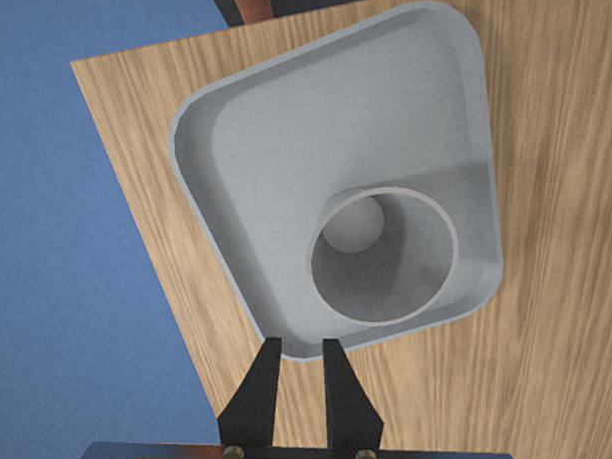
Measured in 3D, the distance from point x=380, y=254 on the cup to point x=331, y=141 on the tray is 0.1 m.
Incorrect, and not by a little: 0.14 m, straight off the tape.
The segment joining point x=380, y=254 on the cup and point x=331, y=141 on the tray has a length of 0.14 m.
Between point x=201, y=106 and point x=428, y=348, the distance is 0.44 m.
